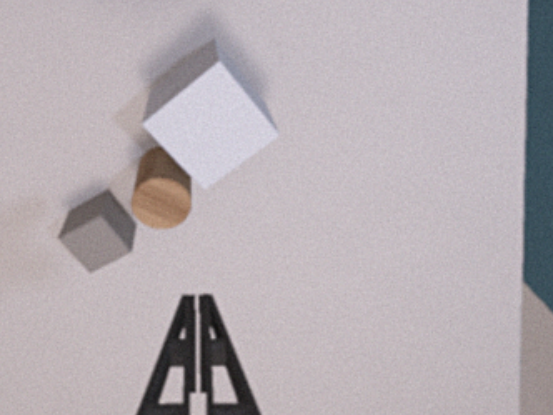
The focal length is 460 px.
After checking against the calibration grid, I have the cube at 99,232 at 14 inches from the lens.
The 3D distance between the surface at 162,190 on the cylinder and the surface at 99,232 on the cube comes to 2.9 inches.
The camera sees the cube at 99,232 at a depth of 14 inches.
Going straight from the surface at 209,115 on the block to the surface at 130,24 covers 3.9 inches.
